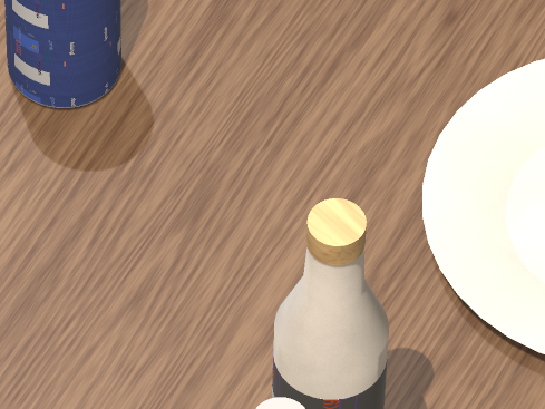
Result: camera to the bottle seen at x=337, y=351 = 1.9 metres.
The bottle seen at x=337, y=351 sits 1.9 metres from the camera.
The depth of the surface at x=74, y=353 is 2 metres.
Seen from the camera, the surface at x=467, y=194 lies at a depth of 2.1 metres.
